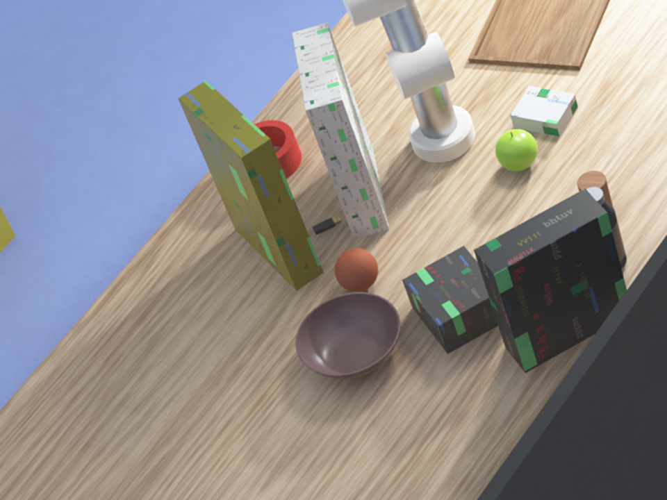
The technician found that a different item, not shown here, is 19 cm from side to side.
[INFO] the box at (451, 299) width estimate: 11 cm.
